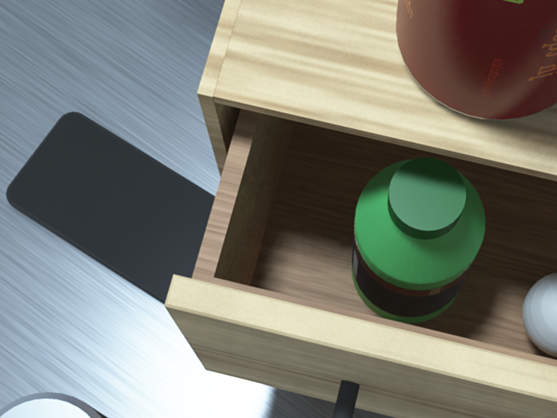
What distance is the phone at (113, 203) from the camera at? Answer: 73.4cm
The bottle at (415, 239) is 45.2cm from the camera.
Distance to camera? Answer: 45.2cm
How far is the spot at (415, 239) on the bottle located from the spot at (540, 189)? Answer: 13.7cm
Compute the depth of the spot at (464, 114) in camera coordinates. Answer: 41.6cm
